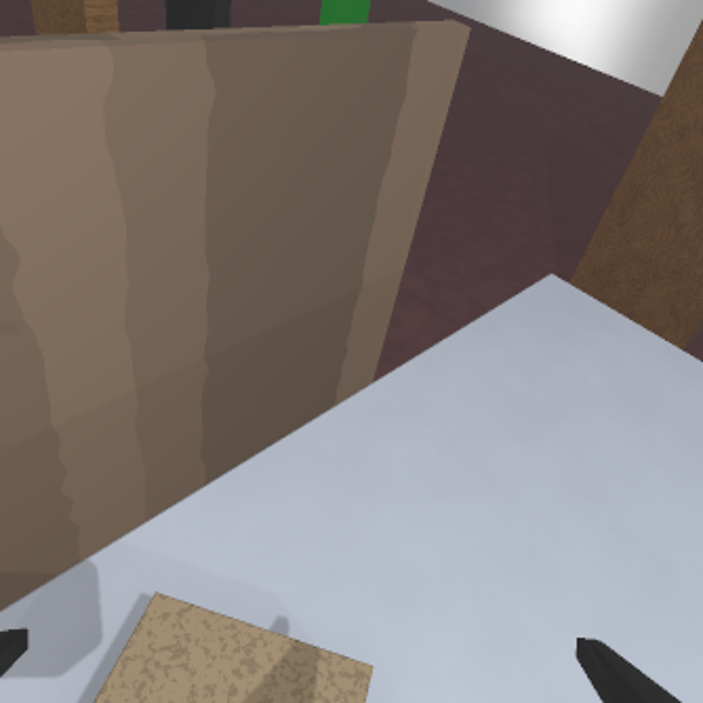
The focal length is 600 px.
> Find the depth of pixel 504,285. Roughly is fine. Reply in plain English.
Roughly 1.73 metres.
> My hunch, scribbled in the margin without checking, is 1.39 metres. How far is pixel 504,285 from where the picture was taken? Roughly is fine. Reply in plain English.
Approximately 1.73 metres.
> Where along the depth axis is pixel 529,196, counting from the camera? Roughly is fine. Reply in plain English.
2.25 metres, roughly.
